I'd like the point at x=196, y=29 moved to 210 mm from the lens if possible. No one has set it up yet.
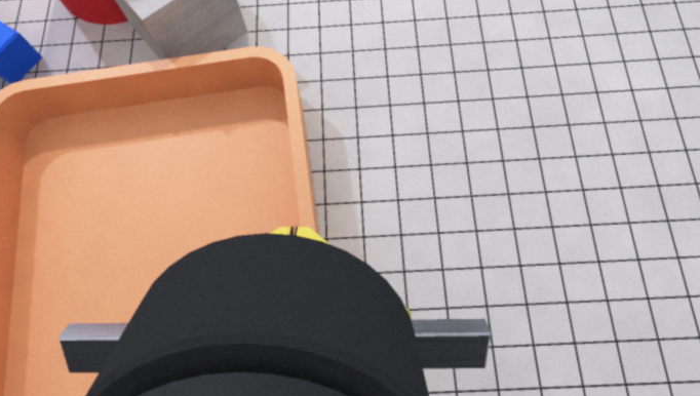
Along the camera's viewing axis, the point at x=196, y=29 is 261 mm out.
